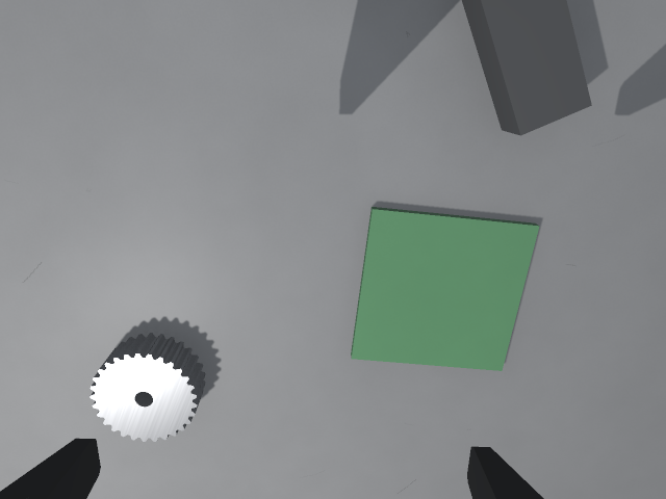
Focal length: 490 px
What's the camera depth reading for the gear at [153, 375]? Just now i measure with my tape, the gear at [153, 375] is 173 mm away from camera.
Using the given value, 173 mm.
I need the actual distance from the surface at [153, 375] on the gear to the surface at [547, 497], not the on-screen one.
I get 176 mm.
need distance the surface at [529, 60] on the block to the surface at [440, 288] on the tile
I get 79 mm.
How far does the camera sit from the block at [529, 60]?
140 mm.
